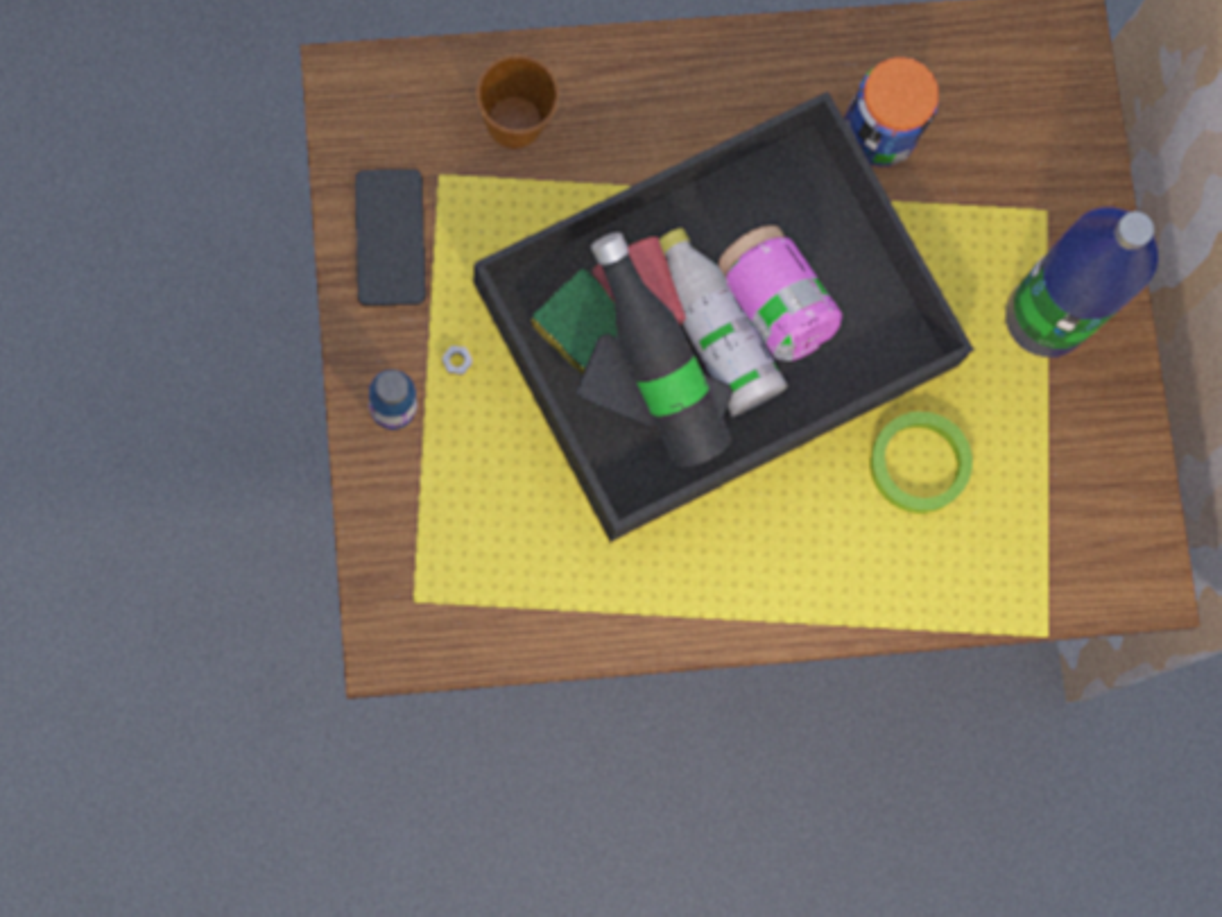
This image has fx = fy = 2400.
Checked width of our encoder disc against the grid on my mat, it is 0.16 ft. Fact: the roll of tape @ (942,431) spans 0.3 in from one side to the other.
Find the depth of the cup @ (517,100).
8.1 ft.
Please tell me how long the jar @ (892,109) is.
0.4 ft.
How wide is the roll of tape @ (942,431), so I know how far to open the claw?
I think there's been a mix-up: it looks like 0.3 ft, not 0.3 in.
